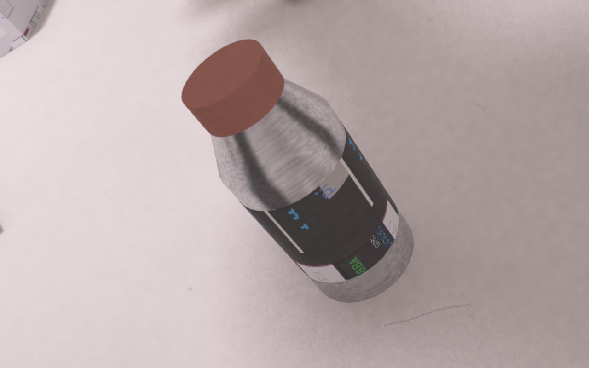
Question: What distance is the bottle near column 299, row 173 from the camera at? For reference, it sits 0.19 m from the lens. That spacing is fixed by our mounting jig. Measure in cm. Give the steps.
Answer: Distance ≈ 19.0 cm (your figure)
So the depth is 19.0 cm.
